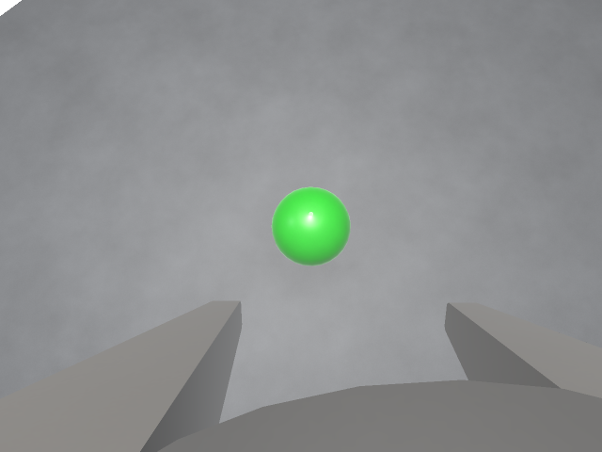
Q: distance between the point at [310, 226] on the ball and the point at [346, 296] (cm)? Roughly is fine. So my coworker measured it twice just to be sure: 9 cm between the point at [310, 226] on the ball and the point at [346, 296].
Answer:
9 cm
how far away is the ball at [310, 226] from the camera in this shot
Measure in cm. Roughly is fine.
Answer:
Roughly 30 cm
